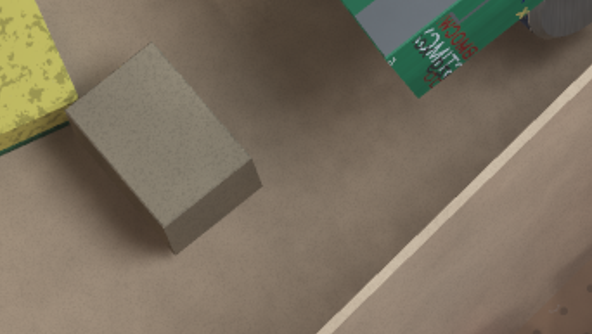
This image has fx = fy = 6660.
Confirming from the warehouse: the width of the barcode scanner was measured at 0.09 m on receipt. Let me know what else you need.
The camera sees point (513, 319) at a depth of 3.1 m.
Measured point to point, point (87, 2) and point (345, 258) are 0.18 m apart.
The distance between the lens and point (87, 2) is 3.19 m.
